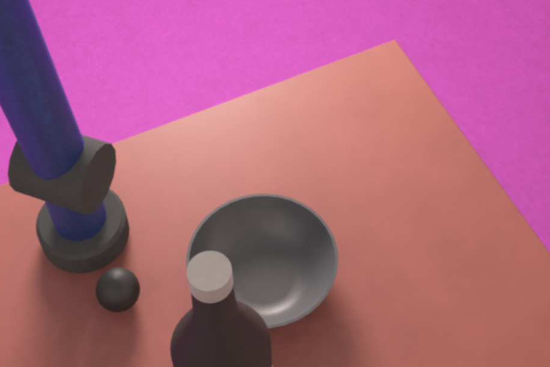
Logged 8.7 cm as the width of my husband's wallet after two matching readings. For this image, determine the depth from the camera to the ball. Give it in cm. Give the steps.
Physical size ≈ 4.1 cm
Edges: (95, 289), (139, 289)
Size in pixels = 139 - 95 = 44 px
Focal length ≈ 980 px
Depth = focal length · physical size / size in pixels = 980 · 4.1 / 44 = 91.3 cm
